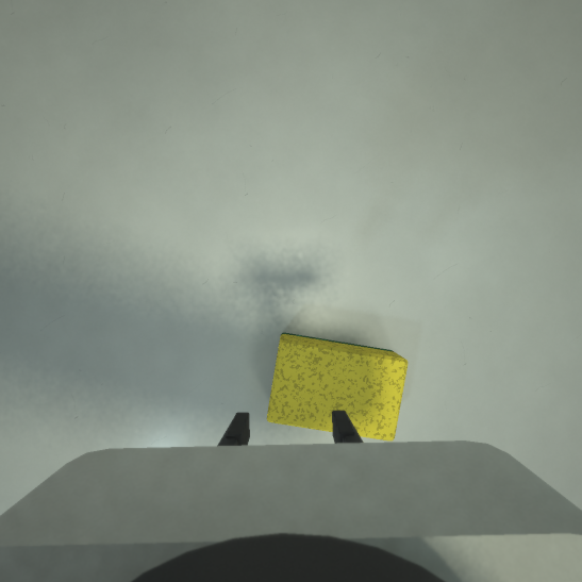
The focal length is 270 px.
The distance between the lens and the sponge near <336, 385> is 19.9 centimeters.
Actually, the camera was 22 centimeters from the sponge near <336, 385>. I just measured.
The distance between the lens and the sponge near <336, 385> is 22 centimeters.
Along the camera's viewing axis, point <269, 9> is 24.4 centimeters out.
